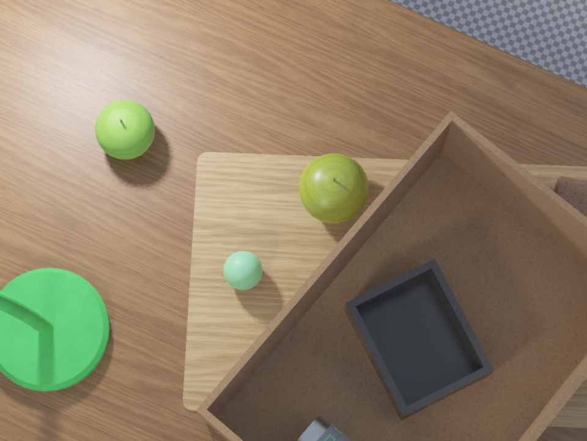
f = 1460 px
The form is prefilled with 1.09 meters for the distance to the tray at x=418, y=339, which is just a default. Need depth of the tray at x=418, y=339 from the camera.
Roughly 1.49 meters.

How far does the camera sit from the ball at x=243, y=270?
I'd estimate 1.48 meters.

